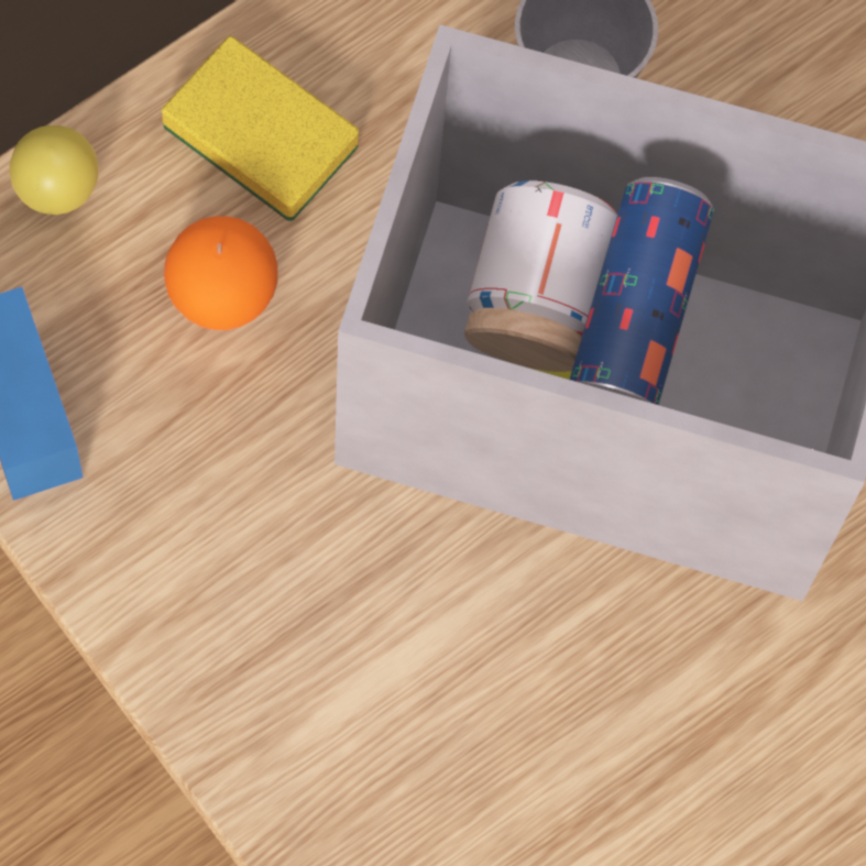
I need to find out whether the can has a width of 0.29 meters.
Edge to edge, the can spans 0.05 meters.
